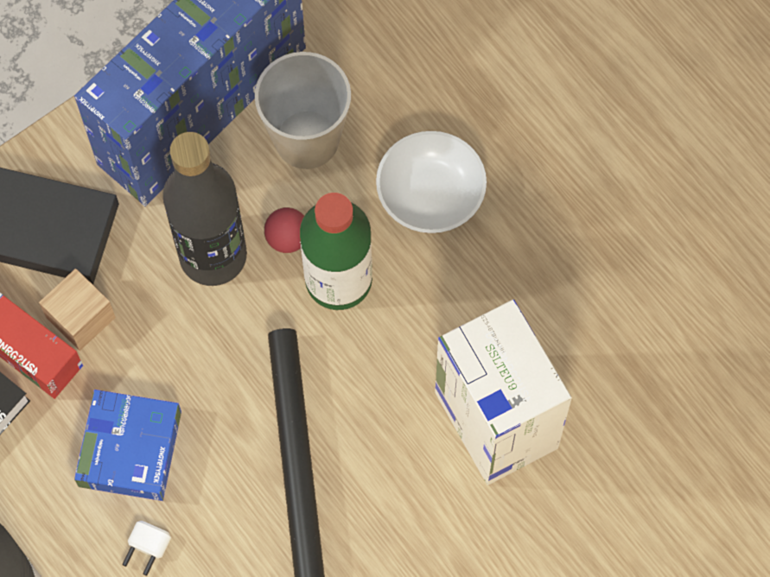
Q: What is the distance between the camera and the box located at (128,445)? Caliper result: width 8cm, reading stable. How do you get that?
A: True size ≈ 8.0 cm (your figure)
Endpoints: (83, 436), (172, 453)
Apparent size = √((172 − 83)² + (453 − 436)²) = 91 px
Focal length ≈ 2160 px
Distance from the camera = focal length × true size ÷ apparent size = 2160 × 8.0 ÷ 91 = 189.9 cm
